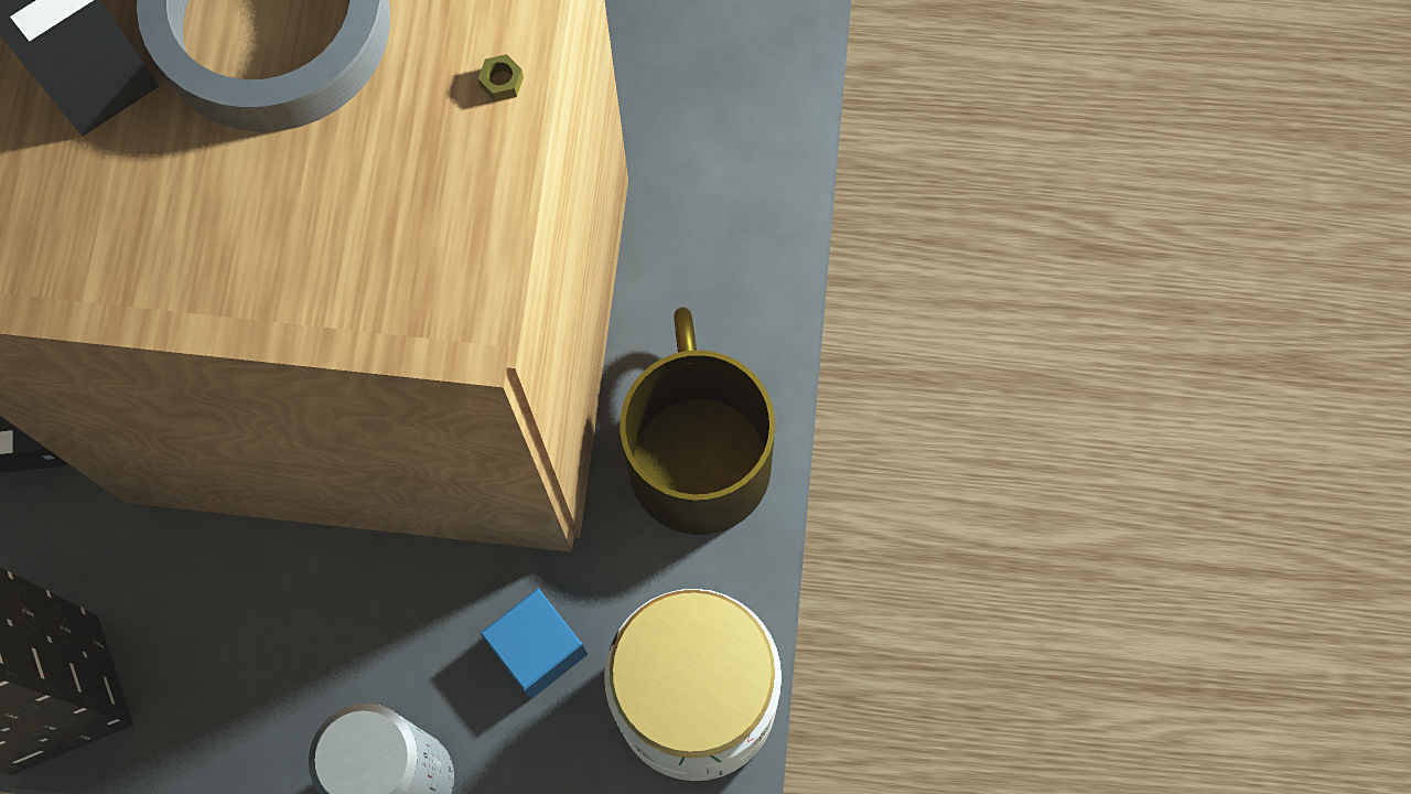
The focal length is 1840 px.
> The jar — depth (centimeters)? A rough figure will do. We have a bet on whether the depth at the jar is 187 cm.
91 cm
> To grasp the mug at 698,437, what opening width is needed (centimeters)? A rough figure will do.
9 cm
